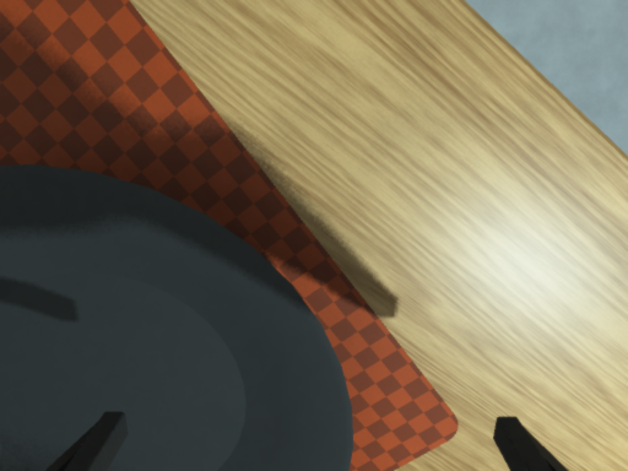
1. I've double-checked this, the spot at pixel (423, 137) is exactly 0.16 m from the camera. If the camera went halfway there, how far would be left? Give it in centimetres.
That comes to 8 cm.
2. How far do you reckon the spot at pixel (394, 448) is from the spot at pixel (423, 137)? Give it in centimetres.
15.3 cm
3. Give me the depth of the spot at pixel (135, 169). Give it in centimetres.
The camera is 16.4 cm from the spot at pixel (135, 169).
